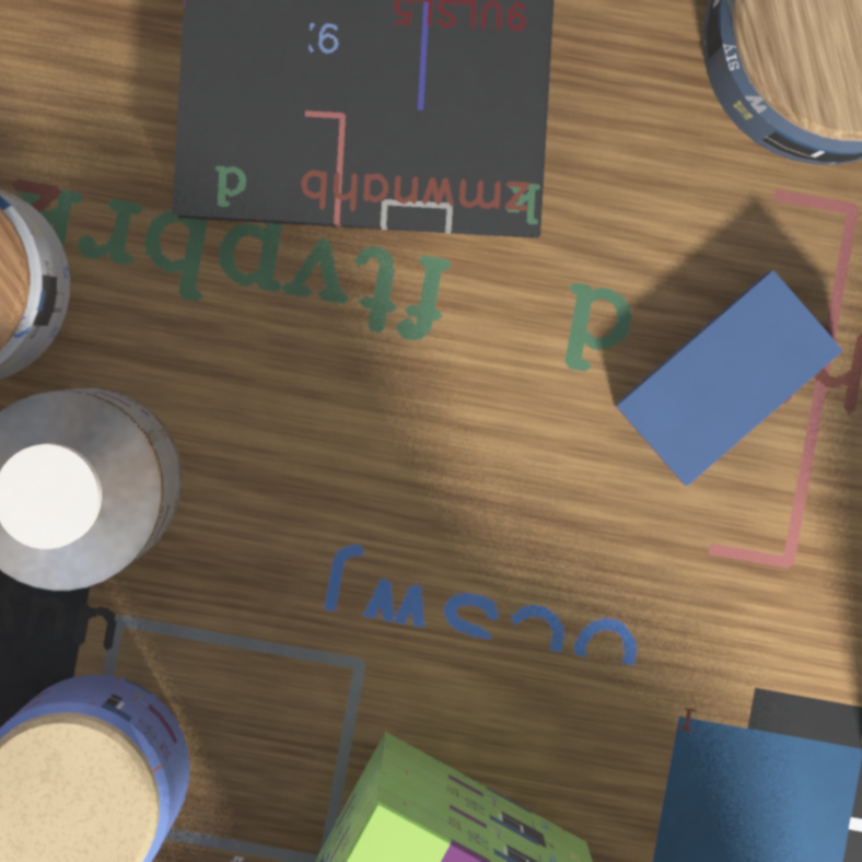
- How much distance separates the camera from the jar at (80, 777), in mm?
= 1170
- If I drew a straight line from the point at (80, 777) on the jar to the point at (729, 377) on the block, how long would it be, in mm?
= 252
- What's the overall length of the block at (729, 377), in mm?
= 66
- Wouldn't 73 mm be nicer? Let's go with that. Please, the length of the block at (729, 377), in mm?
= 66
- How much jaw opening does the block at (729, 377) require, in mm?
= 35
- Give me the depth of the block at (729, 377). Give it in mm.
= 1269
